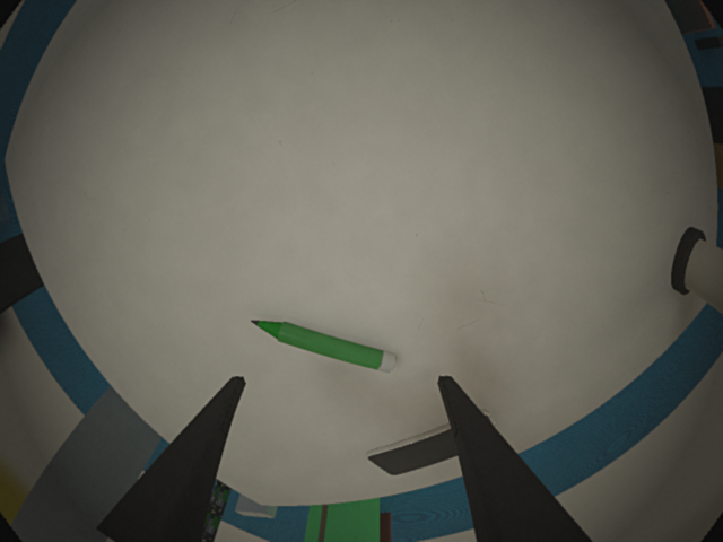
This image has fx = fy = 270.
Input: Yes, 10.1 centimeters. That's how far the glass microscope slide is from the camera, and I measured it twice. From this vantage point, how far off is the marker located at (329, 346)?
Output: Roughly 19.7 centimeters.
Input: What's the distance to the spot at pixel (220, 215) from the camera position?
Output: It's about 17.7 centimeters away.
